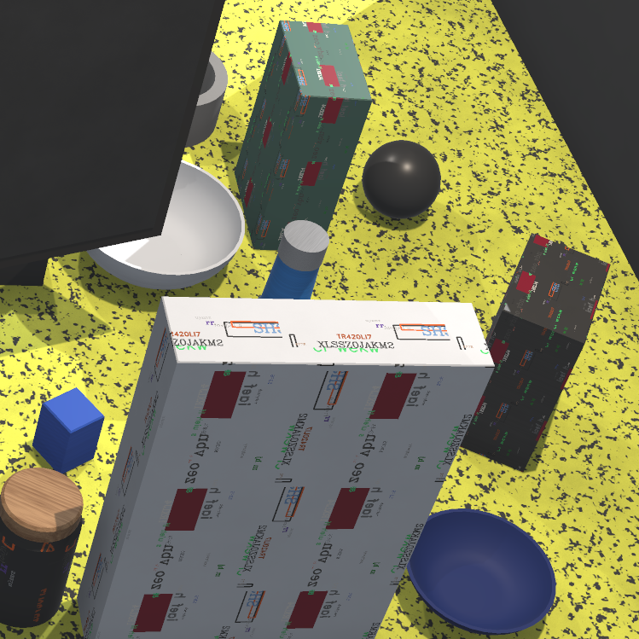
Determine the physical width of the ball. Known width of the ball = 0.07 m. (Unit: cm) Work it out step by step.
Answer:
Actual span: about 7.0 cm (from the question)
Answer: 7.0 cm
